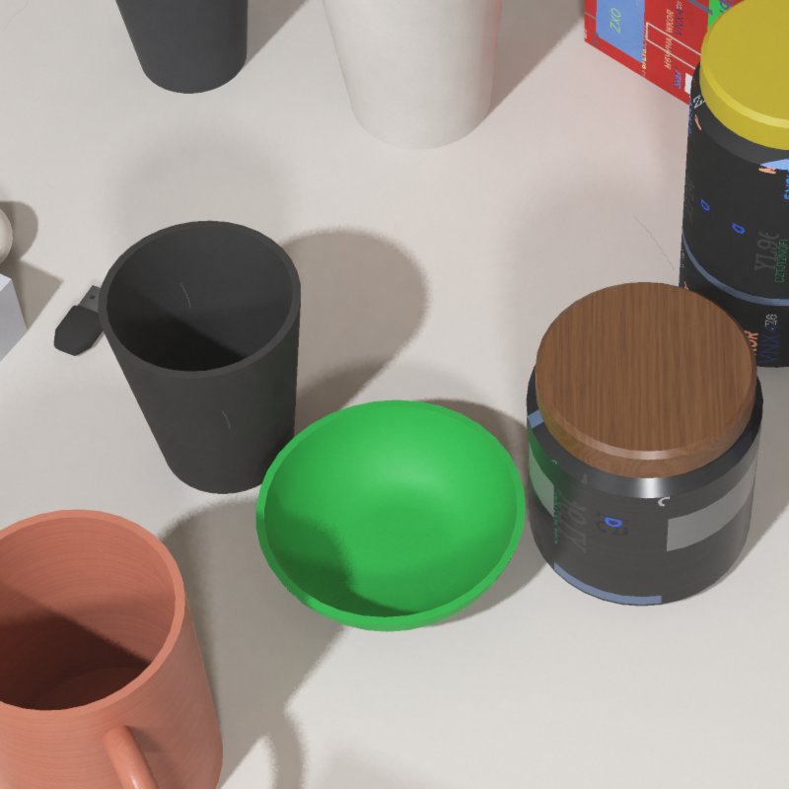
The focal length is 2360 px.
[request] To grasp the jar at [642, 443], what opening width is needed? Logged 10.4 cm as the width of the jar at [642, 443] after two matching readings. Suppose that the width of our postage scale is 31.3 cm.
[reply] 10.4 cm wide.
